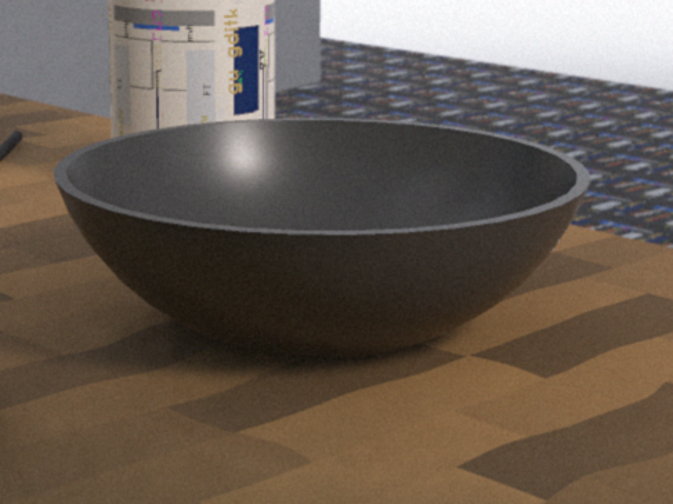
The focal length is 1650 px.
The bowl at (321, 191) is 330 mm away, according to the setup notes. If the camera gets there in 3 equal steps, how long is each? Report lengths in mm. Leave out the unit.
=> 110
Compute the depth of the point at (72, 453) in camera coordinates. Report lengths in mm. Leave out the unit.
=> 236
